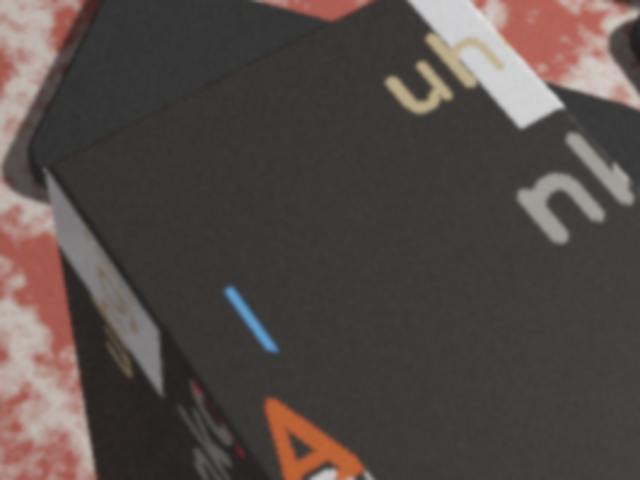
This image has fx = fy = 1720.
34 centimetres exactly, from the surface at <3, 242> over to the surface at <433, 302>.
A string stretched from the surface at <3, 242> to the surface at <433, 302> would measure 34 centimetres.
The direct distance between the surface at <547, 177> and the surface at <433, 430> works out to 5 centimetres.
